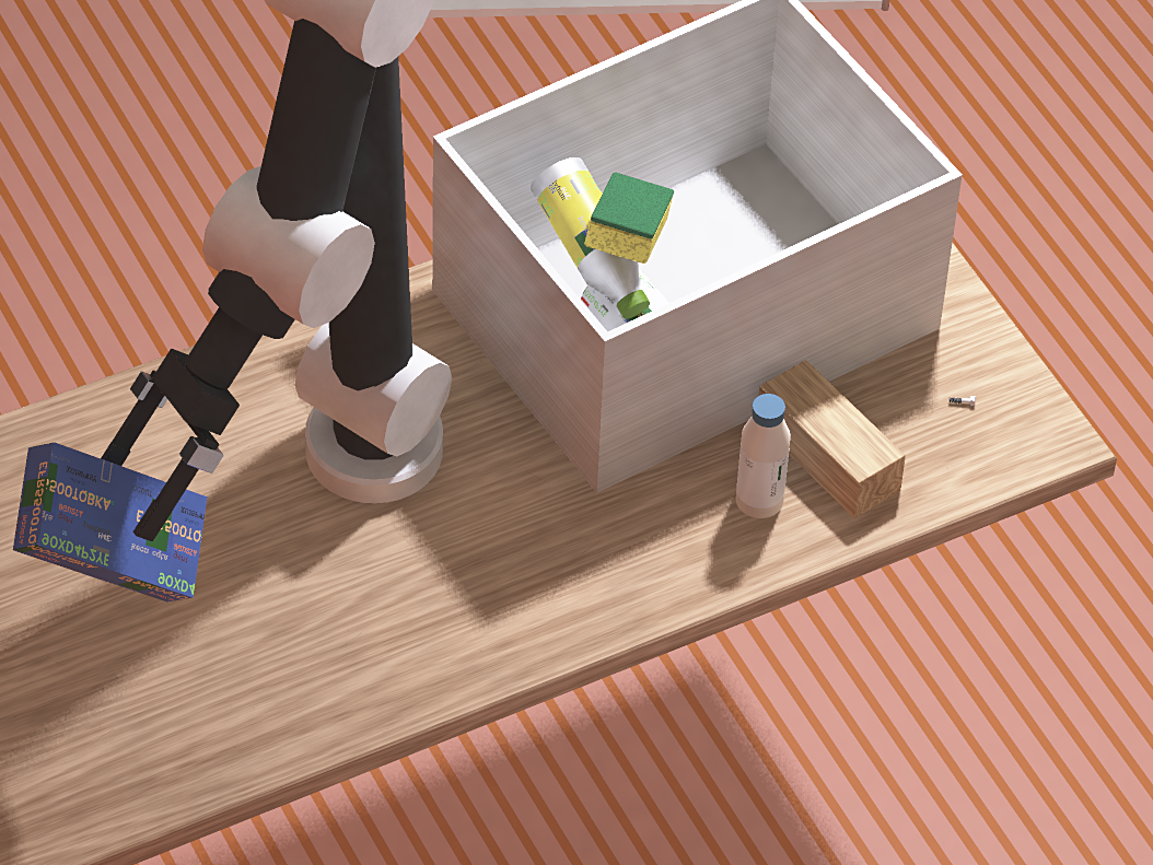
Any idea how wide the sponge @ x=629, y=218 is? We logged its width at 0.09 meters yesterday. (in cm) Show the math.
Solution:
Real span = 9.0 cm, as given
No estimate is needed, so the answer is 9.0 cm.
